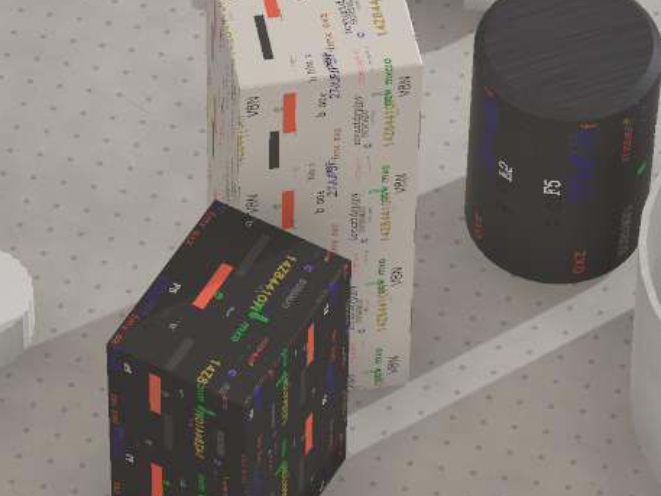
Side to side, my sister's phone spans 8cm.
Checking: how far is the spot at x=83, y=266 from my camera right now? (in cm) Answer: 196cm or so.
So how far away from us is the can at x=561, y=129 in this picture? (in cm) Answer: Estimated at 187cm.
